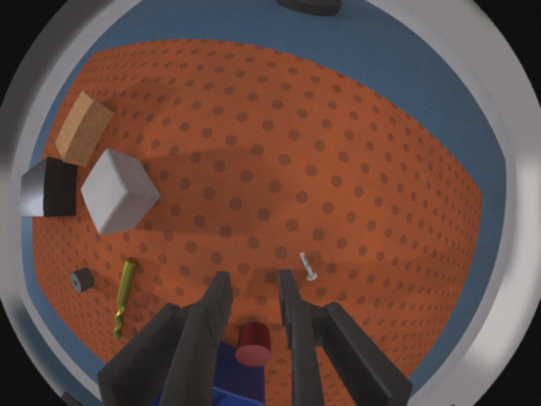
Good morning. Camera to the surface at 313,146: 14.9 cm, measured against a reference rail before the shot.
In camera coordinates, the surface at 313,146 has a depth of 14.9 cm.
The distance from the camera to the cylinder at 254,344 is 10.9 cm.
